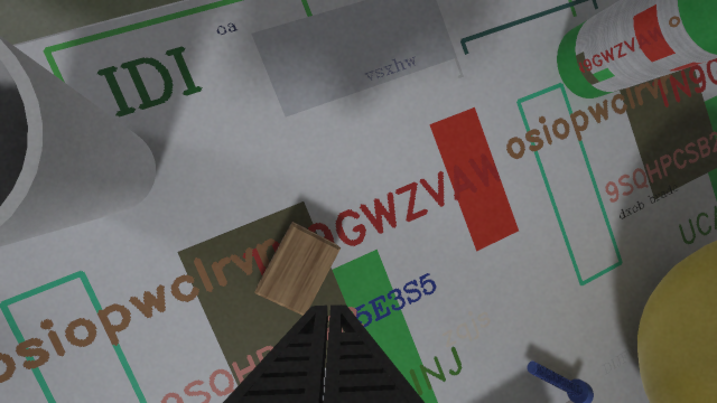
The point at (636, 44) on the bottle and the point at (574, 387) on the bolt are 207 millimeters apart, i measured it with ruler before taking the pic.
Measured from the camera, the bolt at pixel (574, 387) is 217 millimeters away.
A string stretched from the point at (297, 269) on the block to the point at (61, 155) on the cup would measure 109 millimeters.
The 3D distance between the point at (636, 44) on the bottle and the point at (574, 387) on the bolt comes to 207 millimeters.
